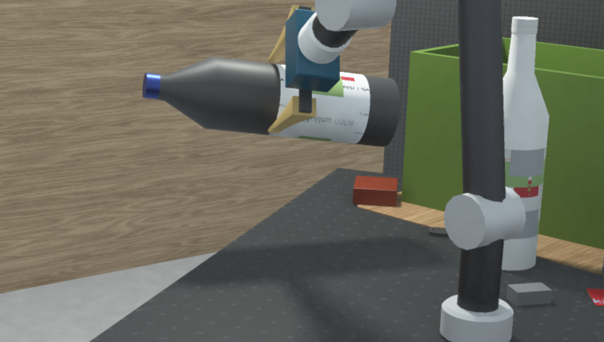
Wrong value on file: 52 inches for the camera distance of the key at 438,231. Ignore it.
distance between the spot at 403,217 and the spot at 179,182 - 103.5 inches
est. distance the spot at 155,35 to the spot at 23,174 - 26.5 inches
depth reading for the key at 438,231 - 57.3 inches
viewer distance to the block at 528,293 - 48 inches
